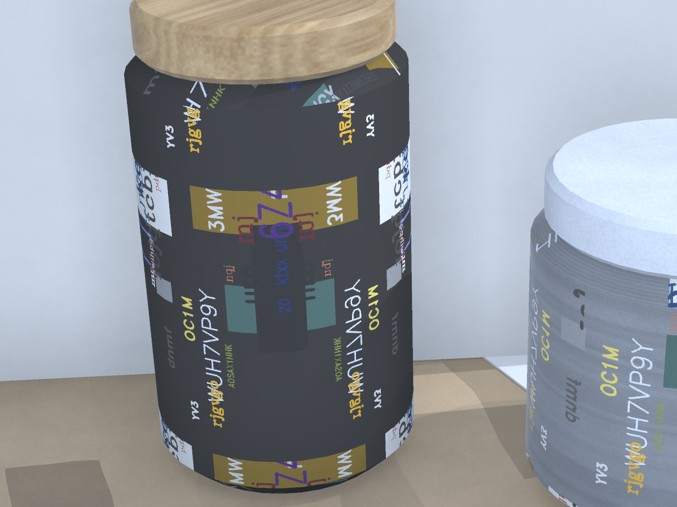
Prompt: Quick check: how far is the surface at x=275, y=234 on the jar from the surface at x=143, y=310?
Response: 110 mm

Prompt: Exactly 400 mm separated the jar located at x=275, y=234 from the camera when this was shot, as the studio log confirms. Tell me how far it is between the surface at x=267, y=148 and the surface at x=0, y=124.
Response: 126 mm

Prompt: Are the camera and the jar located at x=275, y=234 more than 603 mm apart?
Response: nope

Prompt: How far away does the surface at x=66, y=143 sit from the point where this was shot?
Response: 476 mm

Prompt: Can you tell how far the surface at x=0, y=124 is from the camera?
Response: 473 mm

